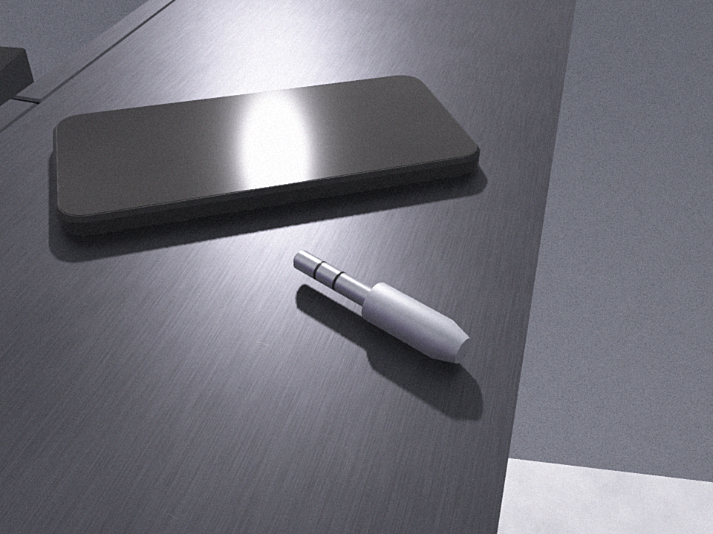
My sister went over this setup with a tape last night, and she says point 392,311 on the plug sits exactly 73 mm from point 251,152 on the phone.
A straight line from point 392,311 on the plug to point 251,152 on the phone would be 73 mm long.
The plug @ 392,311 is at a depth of 151 mm.
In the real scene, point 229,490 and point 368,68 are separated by 170 mm, point to point.
